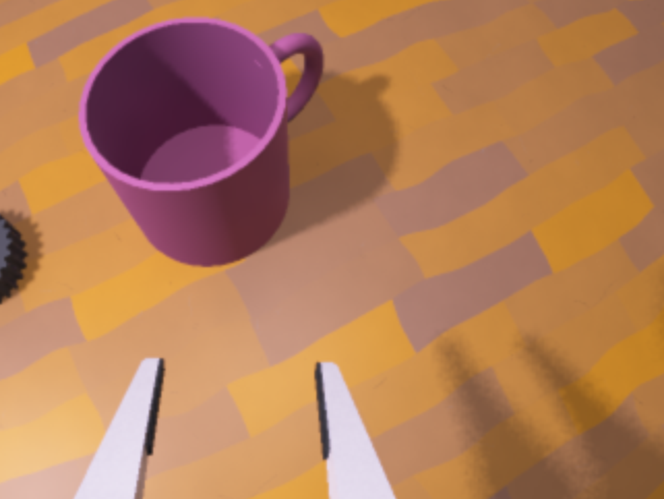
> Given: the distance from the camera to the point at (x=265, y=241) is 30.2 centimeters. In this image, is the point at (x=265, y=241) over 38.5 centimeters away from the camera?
No.
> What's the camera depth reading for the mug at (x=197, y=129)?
Approximately 32.2 centimeters.
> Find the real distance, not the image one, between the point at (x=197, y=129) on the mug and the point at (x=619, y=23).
Approximately 31.9 centimeters.
